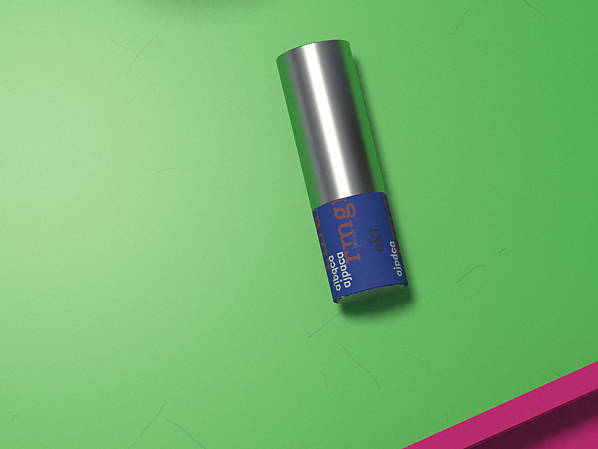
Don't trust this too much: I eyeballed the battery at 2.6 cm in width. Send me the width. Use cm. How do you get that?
Distance ≈ 62.6 cm
Edges: (304, 179), (377, 162)
Size in pixels = √((377 − 304)² + (179 − 162)²) = 75 px
Focal length ≈ 2290 px
True size = distance × size in pixels / focal length = 62.6 × 75 / 2290 = 2.1 cm
